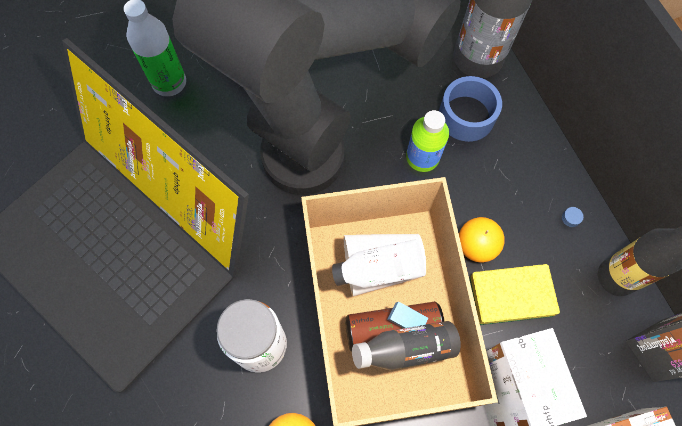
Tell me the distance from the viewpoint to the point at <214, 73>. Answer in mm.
1019

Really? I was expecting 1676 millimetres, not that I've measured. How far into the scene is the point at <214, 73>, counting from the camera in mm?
1019

